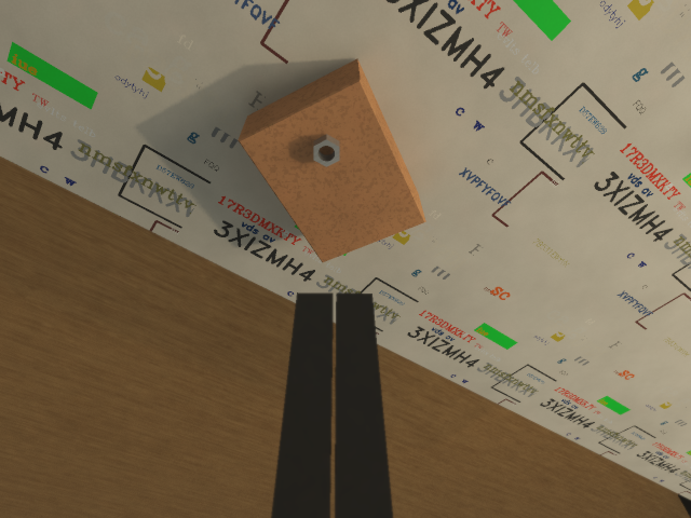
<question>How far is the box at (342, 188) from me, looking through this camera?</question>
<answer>242 millimetres</answer>
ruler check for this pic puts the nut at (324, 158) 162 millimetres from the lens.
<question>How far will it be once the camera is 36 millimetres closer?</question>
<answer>126 millimetres</answer>
